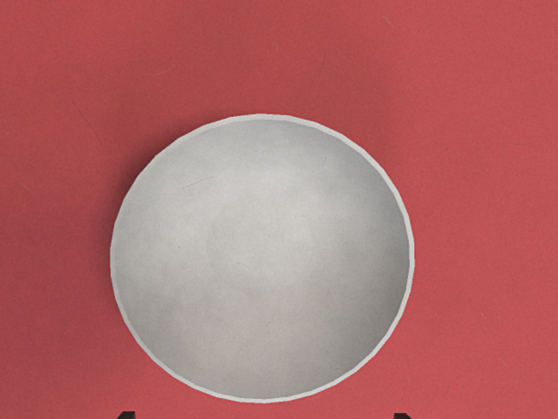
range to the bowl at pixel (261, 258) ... 11.7 in
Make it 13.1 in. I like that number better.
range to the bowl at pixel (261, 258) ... 11.7 in
